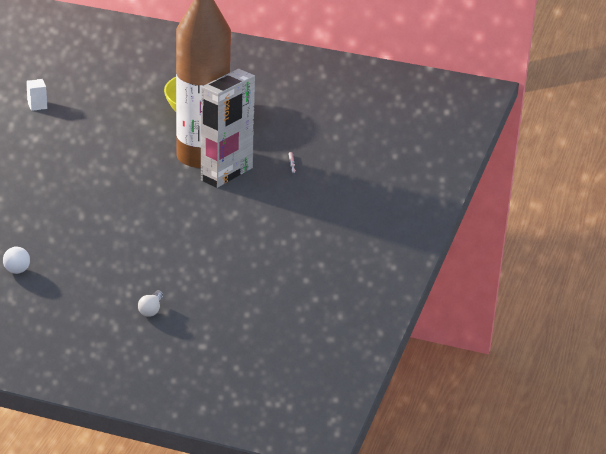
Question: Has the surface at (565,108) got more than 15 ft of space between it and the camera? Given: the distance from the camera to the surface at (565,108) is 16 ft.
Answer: Yes.

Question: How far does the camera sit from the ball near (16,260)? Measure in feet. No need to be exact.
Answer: The depth is 9 ft.

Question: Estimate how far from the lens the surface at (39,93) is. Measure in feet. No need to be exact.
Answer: The camera is 10 ft from the surface at (39,93).

